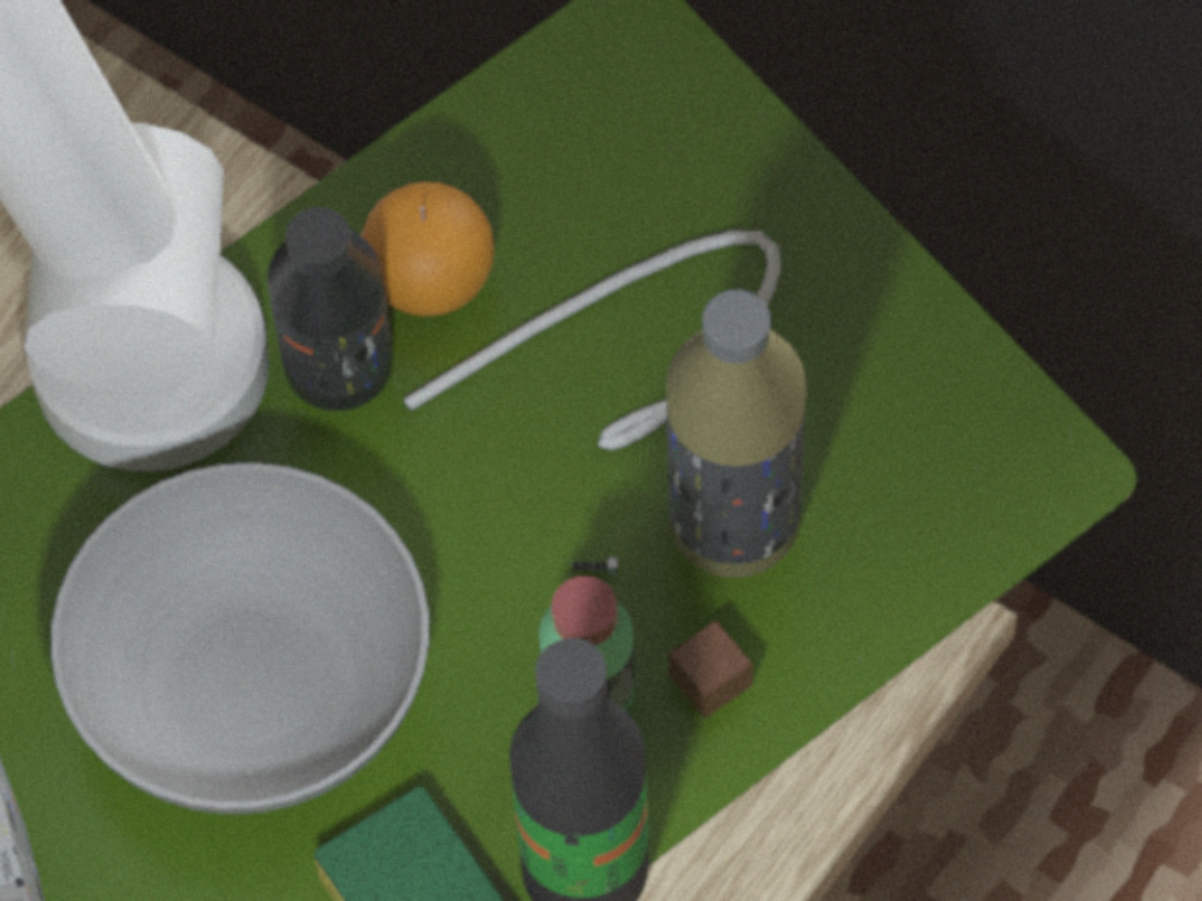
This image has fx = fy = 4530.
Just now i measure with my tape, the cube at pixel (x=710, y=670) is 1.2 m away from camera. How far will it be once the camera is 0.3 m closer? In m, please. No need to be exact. 0.9 m
